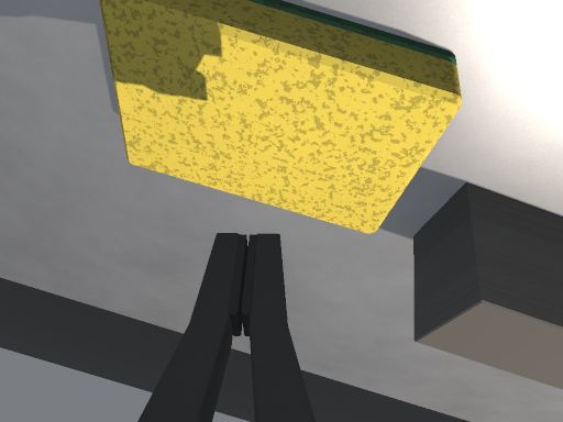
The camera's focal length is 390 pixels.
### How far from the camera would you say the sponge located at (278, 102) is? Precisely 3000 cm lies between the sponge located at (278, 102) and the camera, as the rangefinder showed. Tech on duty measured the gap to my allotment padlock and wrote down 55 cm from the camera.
Roughly 12.4 cm. The 3000 cm figure must have the wrong number or unit.

